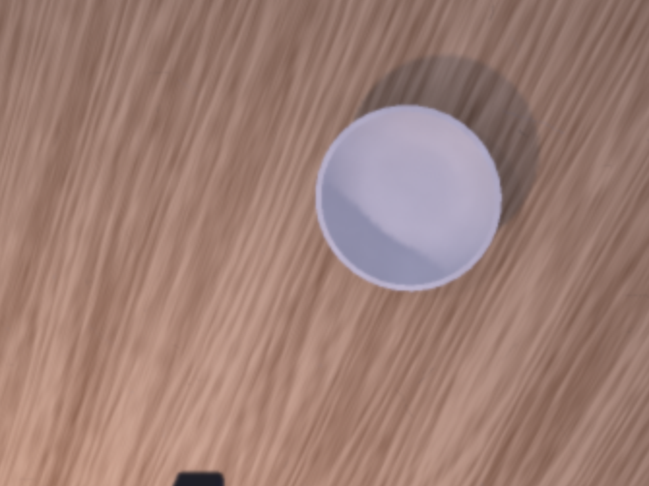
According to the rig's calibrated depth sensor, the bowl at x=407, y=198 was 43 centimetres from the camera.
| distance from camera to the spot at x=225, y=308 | 47 centimetres |
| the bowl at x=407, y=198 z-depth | 43 centimetres |
